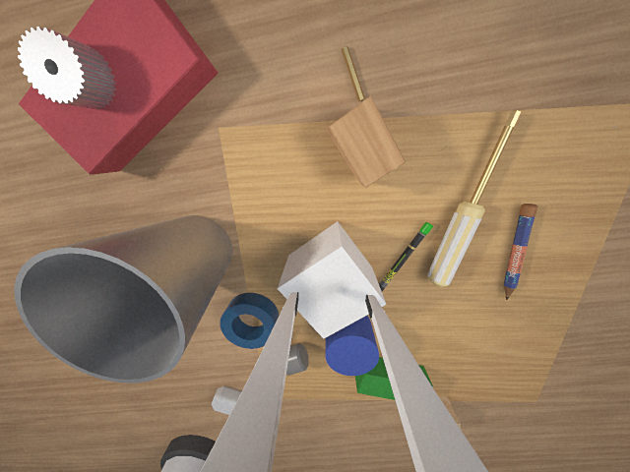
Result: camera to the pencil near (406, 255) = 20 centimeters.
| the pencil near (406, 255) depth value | 20 centimeters |
